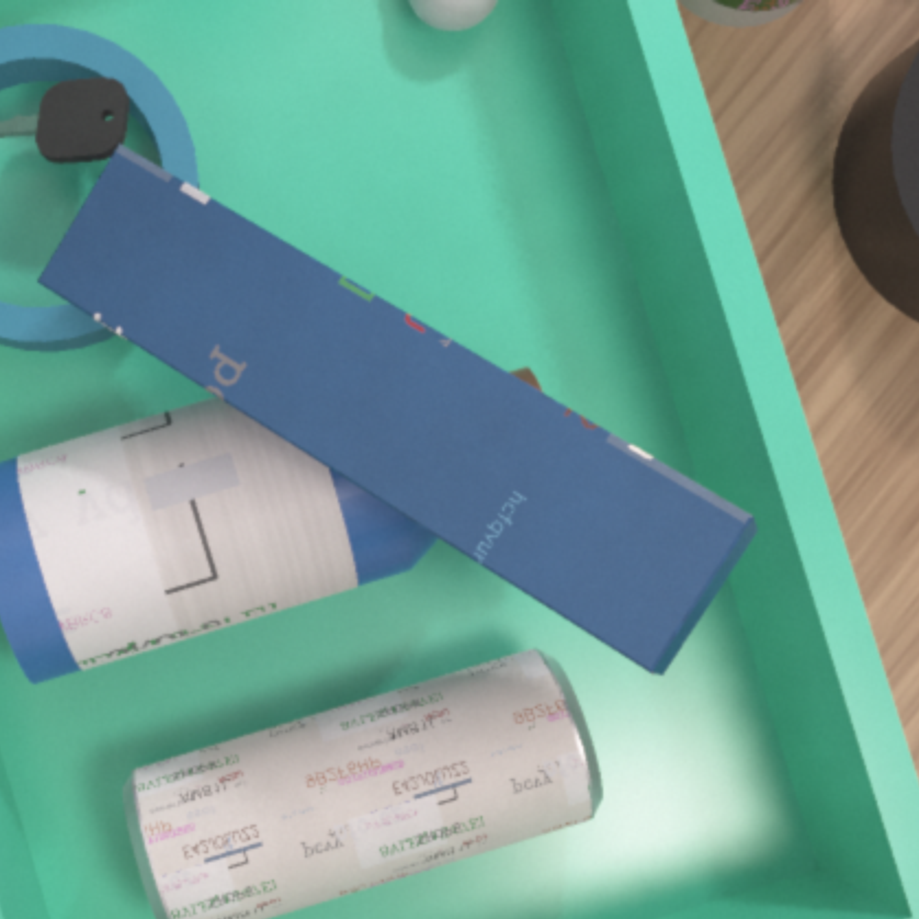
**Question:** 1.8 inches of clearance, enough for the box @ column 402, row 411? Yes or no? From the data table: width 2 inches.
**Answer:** No

